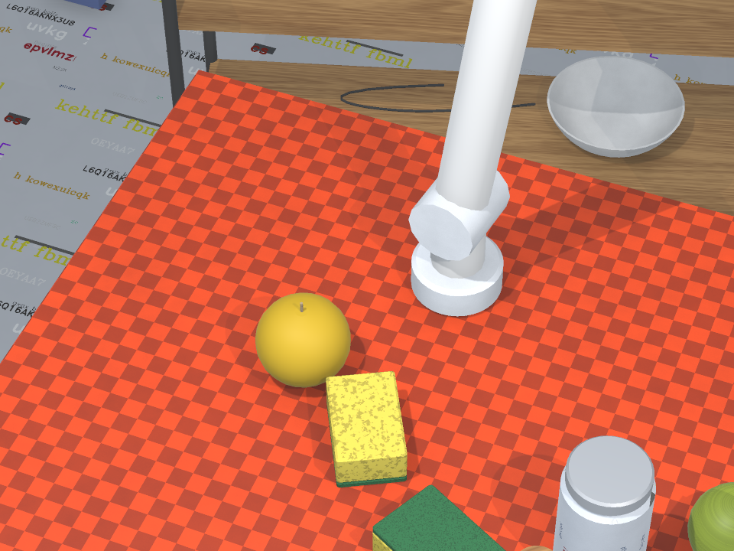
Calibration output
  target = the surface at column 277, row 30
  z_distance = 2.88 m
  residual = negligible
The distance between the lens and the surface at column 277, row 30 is 2.88 m.
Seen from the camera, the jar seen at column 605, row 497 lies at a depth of 1.74 m.
